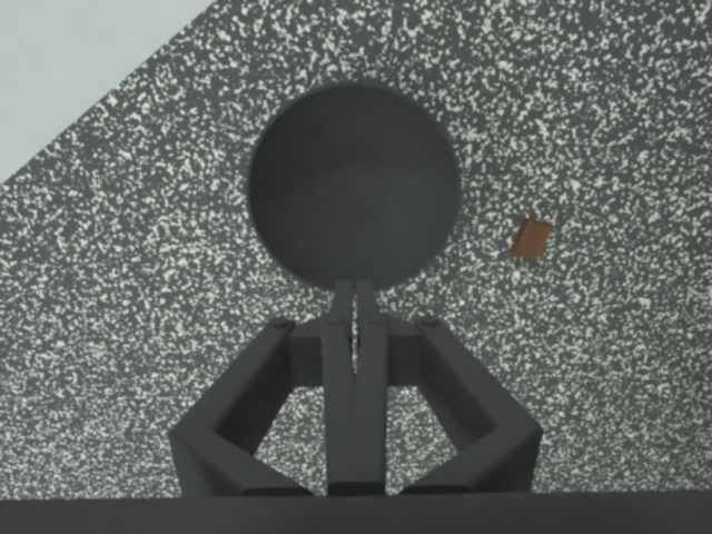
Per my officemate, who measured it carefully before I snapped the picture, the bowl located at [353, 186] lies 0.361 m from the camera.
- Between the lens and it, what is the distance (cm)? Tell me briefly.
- It's 36.1 cm.
